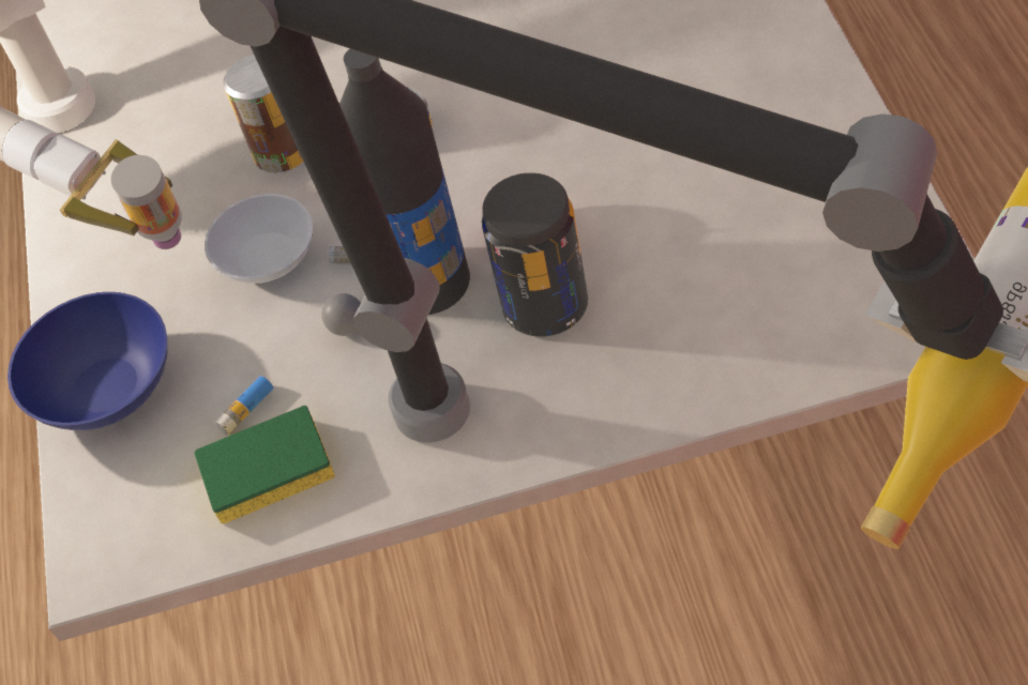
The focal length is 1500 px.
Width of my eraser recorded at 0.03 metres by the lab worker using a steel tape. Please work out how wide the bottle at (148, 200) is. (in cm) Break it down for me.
Depth ≈ 146.1 cm
Endpoints: (128, 213), (172, 191)
Size in pixels = sqrt((172 - 128)^2 + (213 - 191)^2) = 49 px
Real size = depth * size in pixels / focal length = 146.1 * 49 / 1500 = 4.8 cm
